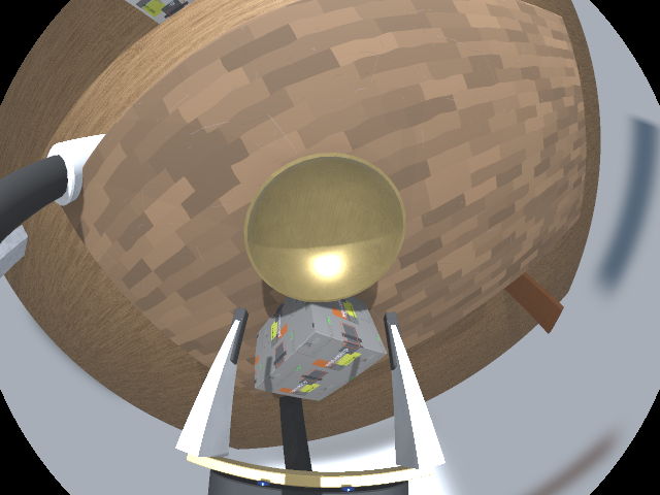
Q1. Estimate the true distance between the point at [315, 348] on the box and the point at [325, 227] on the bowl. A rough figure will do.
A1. approx. 0.13 metres

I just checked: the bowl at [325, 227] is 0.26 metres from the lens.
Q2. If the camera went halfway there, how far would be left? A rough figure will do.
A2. 0.13 metres

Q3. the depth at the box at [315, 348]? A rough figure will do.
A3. approx. 0.22 metres

